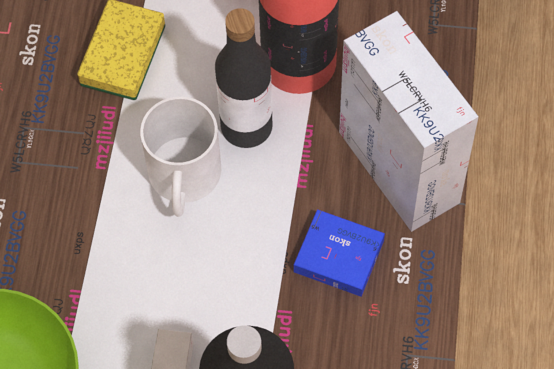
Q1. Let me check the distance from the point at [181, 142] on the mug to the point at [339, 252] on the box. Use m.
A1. 0.23

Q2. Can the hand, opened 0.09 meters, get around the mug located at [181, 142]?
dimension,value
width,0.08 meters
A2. yes

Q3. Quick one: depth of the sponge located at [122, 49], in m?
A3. 1.86

